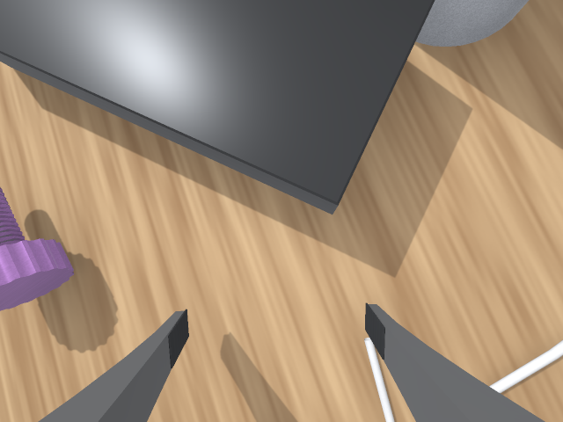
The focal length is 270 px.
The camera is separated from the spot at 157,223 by 13.9 cm.
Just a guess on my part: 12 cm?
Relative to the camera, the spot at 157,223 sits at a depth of 13.9 cm.
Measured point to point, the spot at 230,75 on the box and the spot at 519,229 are 13.5 cm apart.
